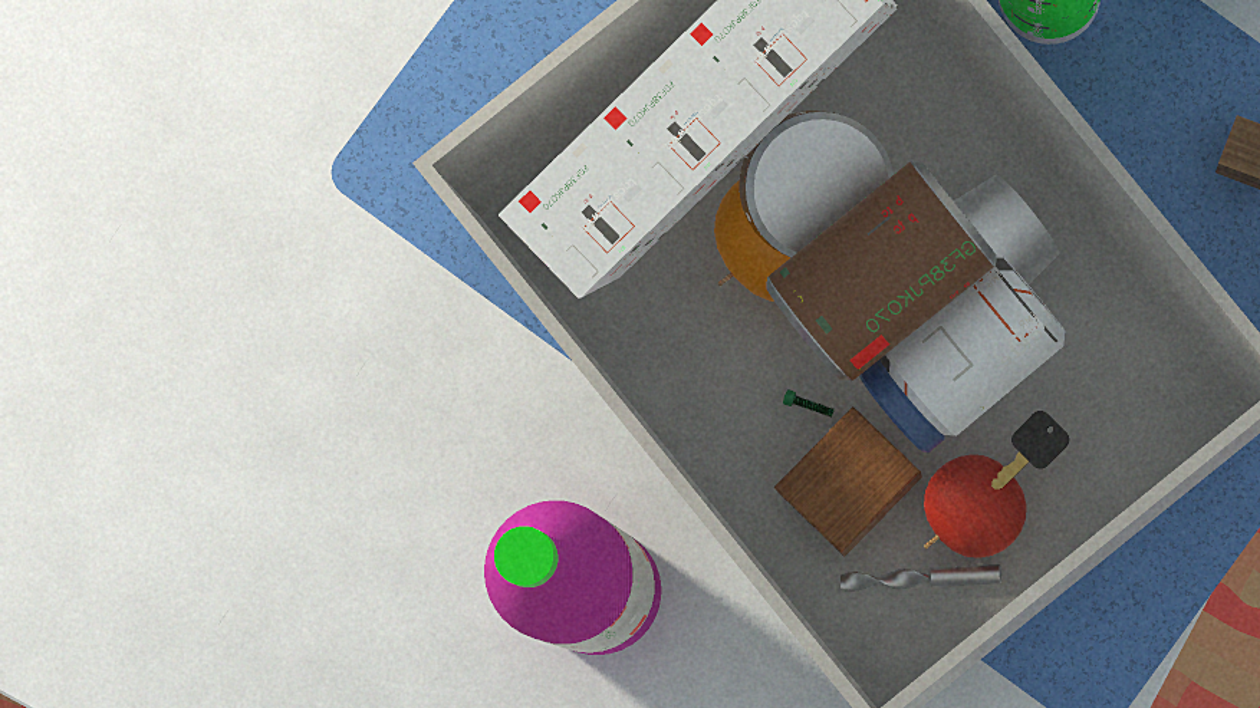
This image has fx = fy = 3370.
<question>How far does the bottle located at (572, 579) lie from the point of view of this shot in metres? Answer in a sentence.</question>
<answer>The camera is separated from the bottle located at (572, 579) by 1.76 metres.</answer>
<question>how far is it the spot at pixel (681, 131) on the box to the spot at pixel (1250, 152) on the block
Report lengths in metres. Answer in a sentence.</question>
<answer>The spot at pixel (681, 131) on the box and the spot at pixel (1250, 152) on the block are 0.4 metres apart.</answer>
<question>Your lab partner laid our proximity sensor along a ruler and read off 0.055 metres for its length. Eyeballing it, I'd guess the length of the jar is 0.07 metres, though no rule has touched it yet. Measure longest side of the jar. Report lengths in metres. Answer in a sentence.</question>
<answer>The overall length of the jar works out to 0.11 metres.</answer>
